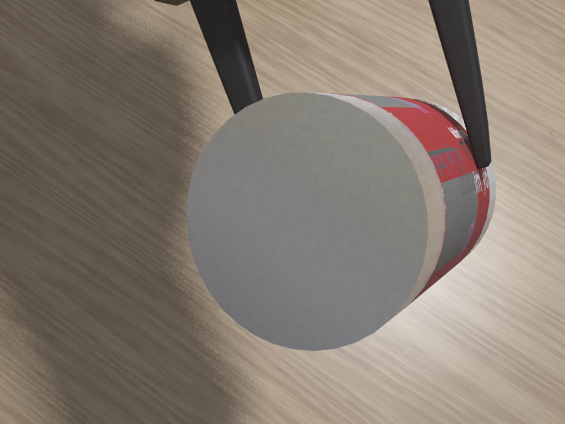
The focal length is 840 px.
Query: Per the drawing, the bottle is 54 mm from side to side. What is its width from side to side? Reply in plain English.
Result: Measured across, the bottle comes to 54 mm.
